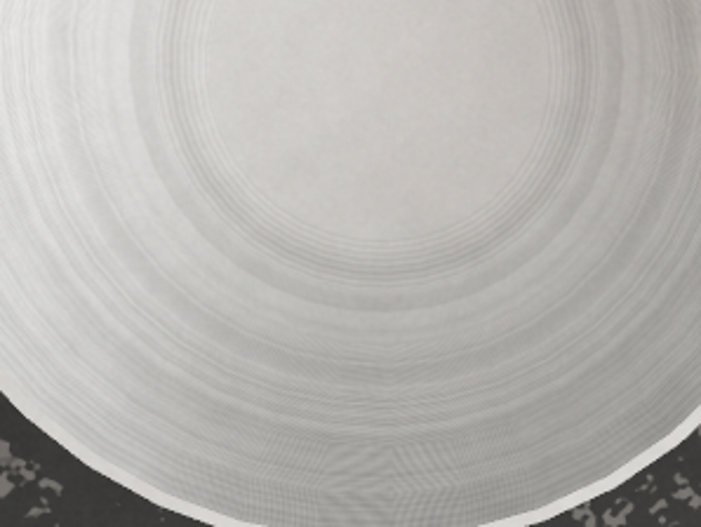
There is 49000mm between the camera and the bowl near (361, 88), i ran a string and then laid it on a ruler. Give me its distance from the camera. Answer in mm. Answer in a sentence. Roughly 285mm. The 49000mm figure must have the wrong number or unit.
